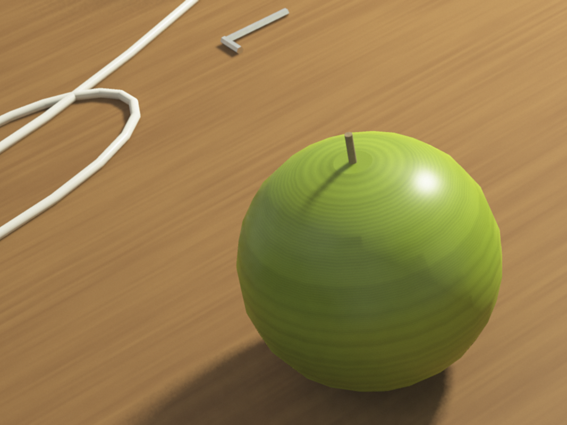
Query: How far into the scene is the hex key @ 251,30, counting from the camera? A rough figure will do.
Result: Roughly 29 inches.
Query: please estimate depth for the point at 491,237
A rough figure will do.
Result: Roughly 20 inches.
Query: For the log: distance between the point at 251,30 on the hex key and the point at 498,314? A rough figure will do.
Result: Roughly 9 inches.
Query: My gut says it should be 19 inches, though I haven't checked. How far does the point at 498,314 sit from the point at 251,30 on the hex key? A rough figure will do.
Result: Roughly 9 inches.
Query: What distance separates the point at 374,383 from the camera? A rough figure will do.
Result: Roughly 20 inches.
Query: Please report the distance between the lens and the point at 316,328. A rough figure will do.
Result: Roughly 19 inches.
